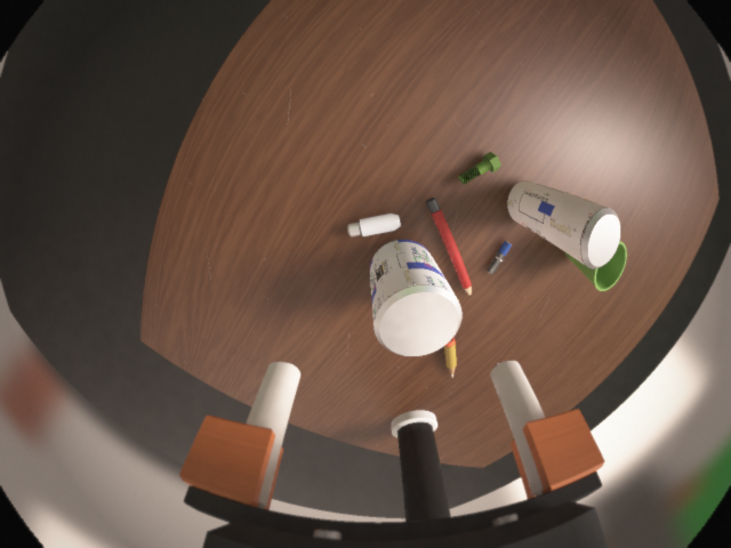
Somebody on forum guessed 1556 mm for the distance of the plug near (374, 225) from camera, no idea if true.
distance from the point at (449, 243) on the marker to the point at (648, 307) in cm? approx. 60.3 cm
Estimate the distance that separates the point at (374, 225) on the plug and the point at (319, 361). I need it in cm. approx. 22.2 cm
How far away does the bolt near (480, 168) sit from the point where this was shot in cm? approx. 23.7 cm
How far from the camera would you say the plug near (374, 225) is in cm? approx. 26.1 cm
